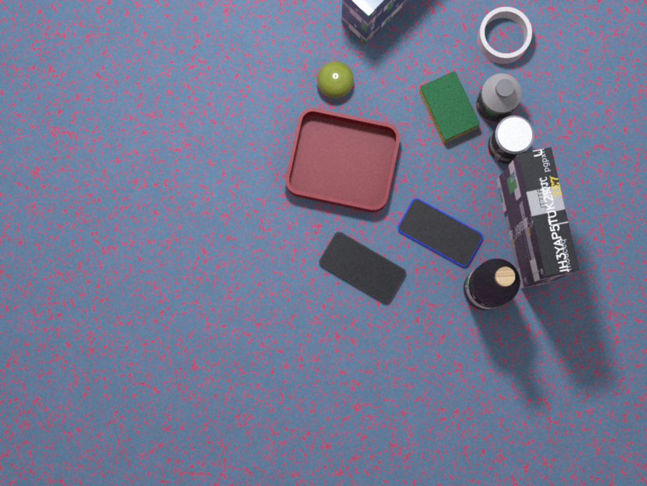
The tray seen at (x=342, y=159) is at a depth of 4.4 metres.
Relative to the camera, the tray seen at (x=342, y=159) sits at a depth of 4.4 metres.
